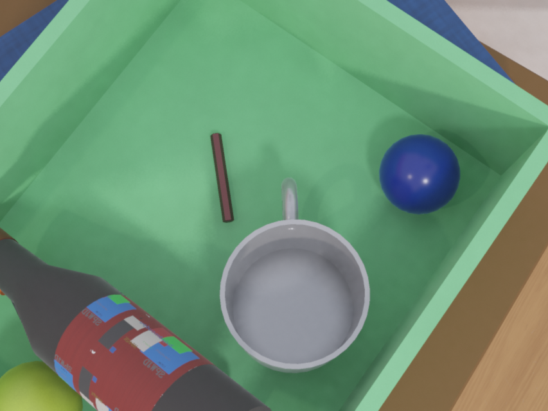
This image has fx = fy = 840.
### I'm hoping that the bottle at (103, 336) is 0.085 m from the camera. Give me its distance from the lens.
0.466 m or so.

